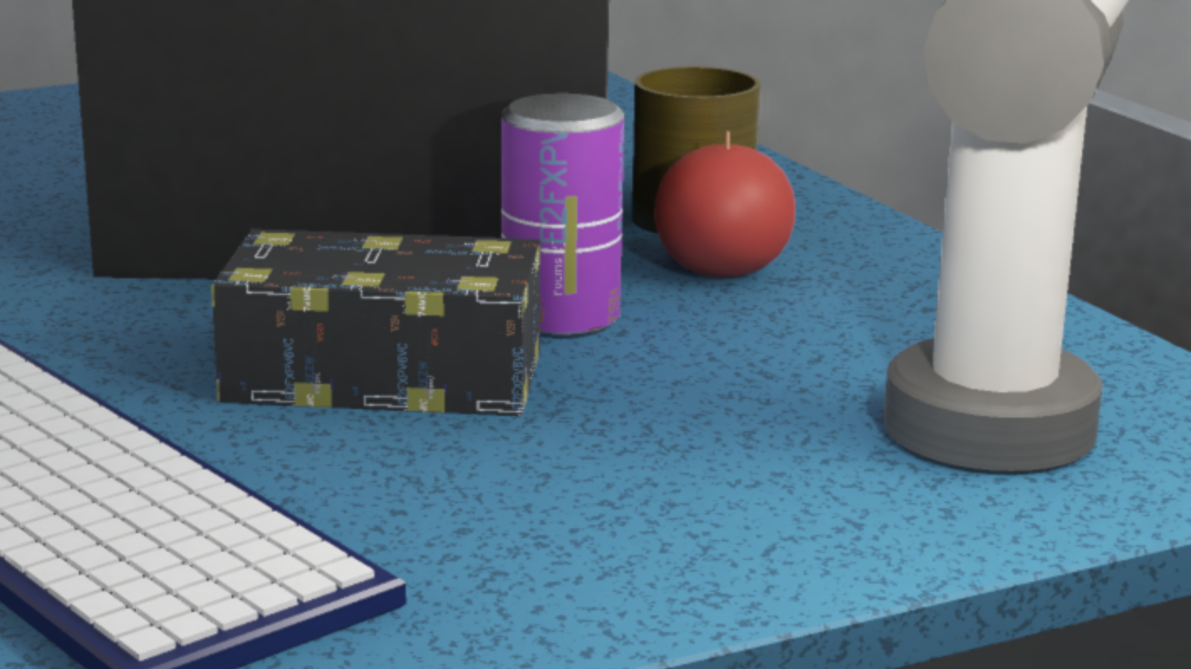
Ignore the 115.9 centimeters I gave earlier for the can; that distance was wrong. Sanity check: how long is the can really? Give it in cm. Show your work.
Depth: about 117.8 cm
Edges: (562, 94), (562, 337)
Size in pixels = 337 - 94 = 243 px
Focal length: about 2170 px
Real size = depth * size in pixels / focal length = 117.8 * 243 / 2170 = 13.2 cm
